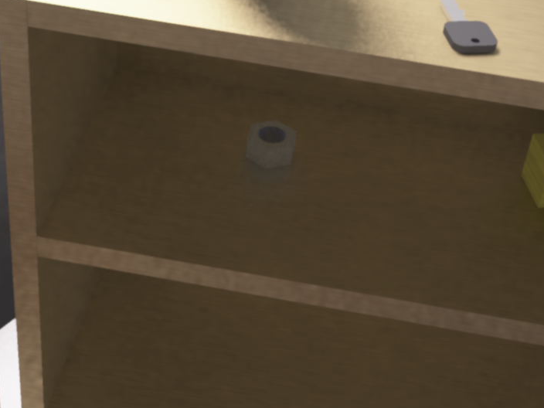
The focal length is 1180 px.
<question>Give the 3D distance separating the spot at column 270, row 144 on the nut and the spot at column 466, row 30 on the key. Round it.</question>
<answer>It comes to 17 cm.</answer>
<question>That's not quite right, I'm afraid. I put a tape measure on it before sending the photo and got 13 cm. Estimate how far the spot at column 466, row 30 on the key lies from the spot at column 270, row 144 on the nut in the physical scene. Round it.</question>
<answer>13 cm, going by the figure you gave.</answer>
